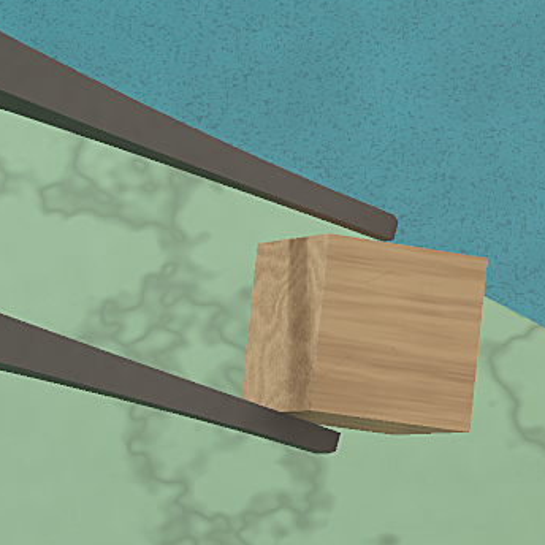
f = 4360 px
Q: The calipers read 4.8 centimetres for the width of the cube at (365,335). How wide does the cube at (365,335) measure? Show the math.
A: Physical size ≈ 4.8 cm (from the question)
No estimate is needed, so the answer is 4.8 cm.
